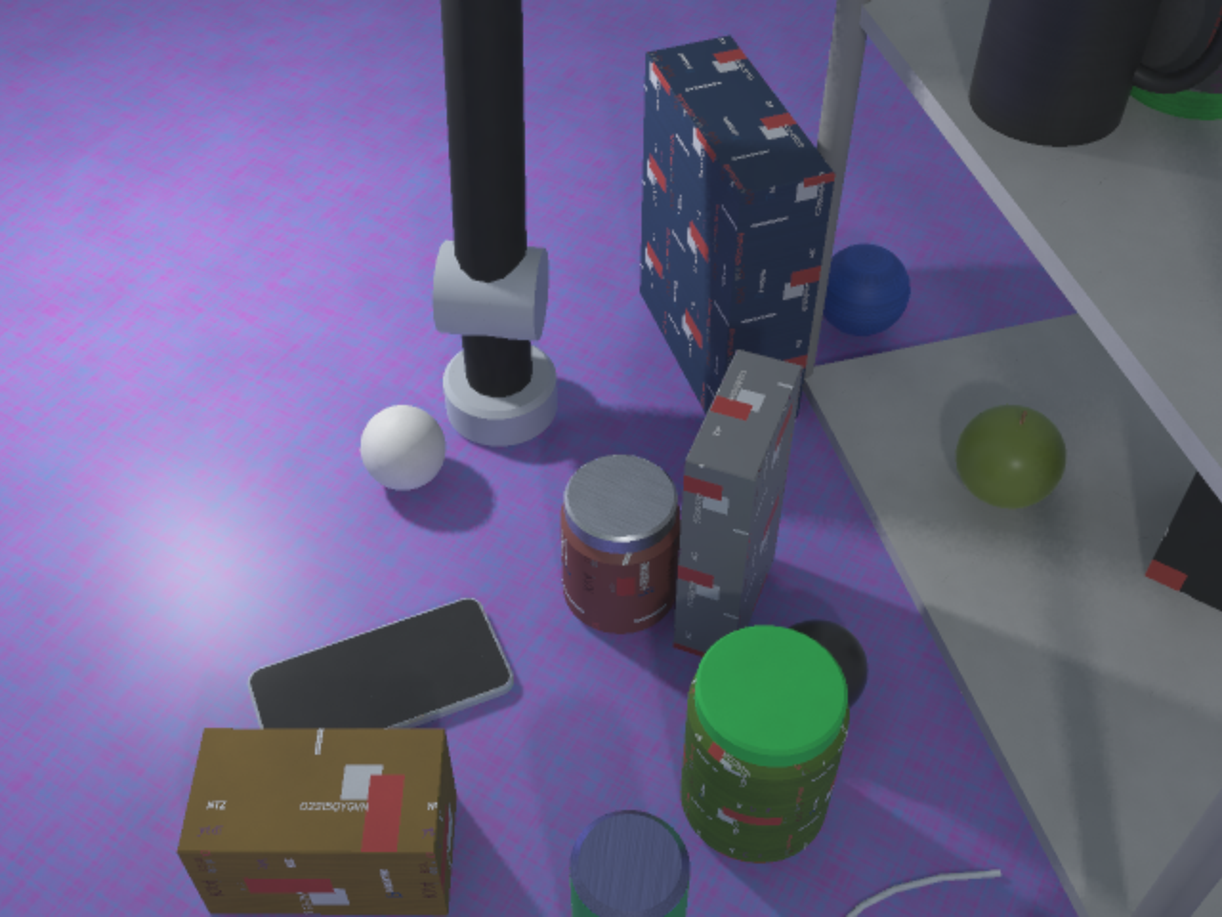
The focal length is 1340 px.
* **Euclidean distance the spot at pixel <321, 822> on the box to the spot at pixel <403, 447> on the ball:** 27.5 cm
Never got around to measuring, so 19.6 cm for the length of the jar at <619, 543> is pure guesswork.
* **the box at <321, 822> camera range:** 66.9 cm
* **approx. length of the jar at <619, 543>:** 10.9 cm
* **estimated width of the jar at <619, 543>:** 6.7 cm
